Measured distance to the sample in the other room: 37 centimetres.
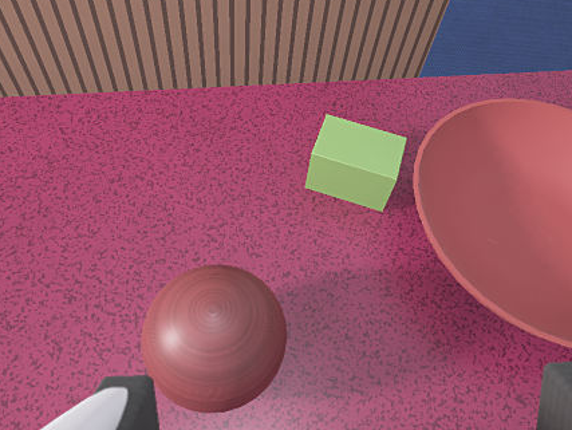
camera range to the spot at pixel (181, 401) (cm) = 20
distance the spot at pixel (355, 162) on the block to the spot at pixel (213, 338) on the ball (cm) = 14
